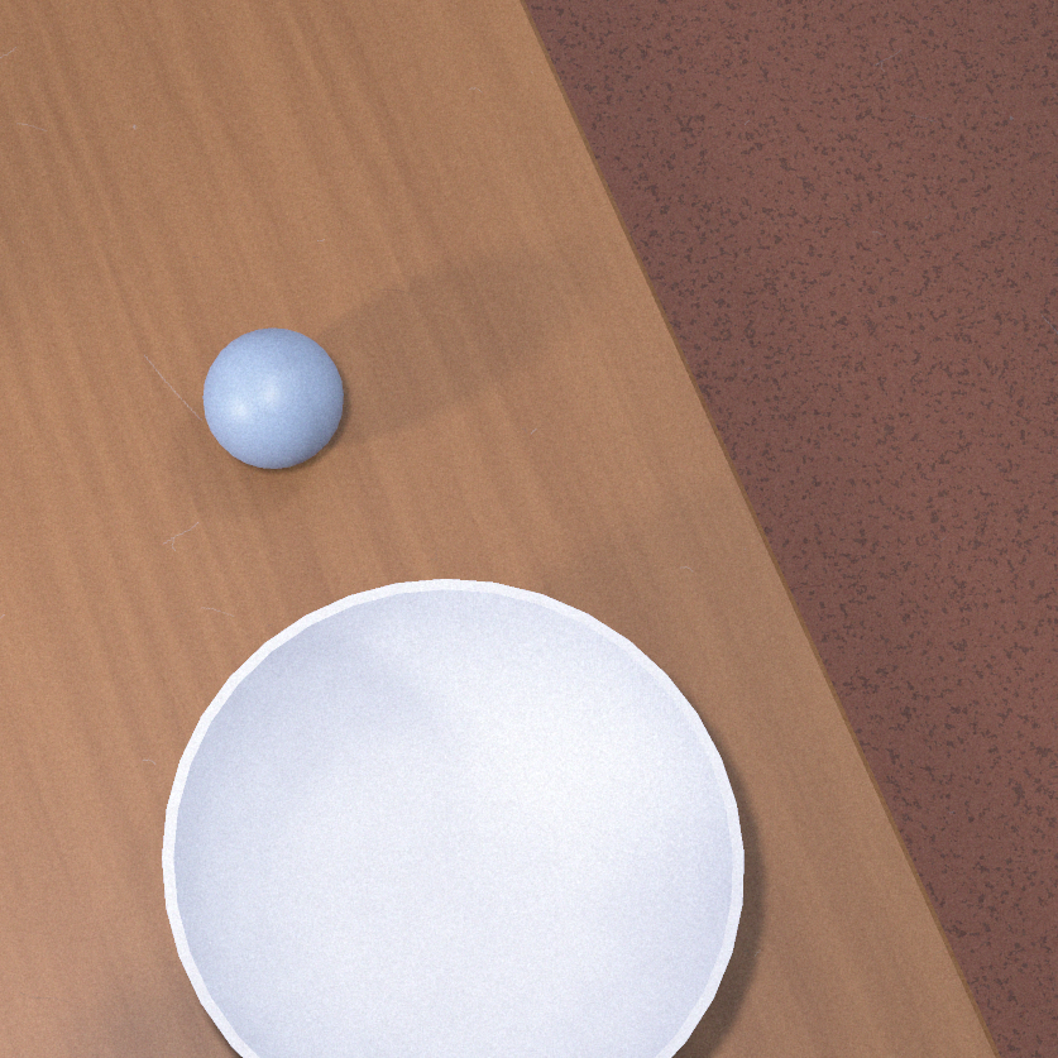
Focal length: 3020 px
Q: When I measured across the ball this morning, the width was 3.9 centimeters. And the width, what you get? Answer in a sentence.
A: It's 3.9 centimeters, as stated.
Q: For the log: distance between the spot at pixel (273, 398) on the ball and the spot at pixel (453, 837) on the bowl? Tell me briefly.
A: 13.1 centimeters
